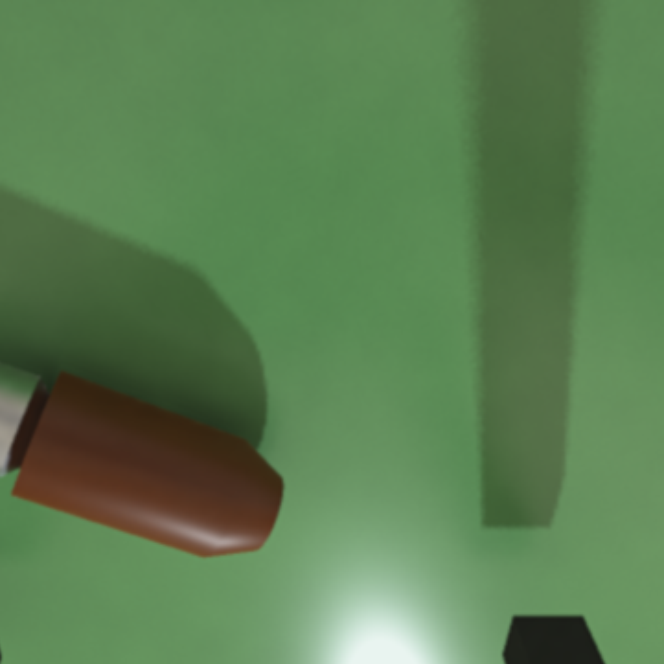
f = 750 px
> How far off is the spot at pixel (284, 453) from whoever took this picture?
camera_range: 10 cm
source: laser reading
That's 10 cm.
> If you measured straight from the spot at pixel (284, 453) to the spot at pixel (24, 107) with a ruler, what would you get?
Straight line: 5.2 cm.
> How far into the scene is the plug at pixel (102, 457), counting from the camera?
Depth: 8.1 cm.
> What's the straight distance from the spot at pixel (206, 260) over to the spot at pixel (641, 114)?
4.9 cm
